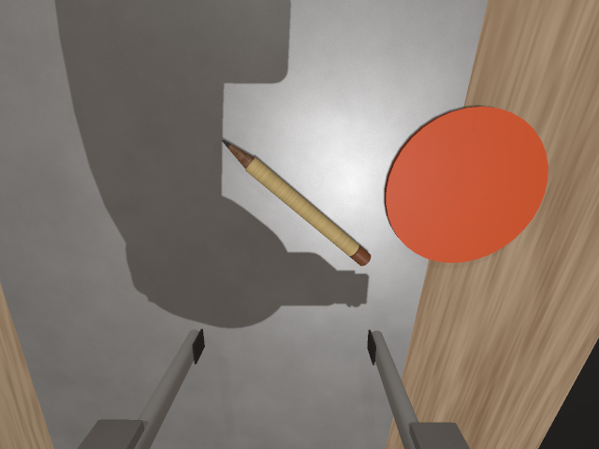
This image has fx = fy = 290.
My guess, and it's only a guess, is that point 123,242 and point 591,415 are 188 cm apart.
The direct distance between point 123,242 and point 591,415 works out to 204 cm.
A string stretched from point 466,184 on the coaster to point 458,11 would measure 9 cm.
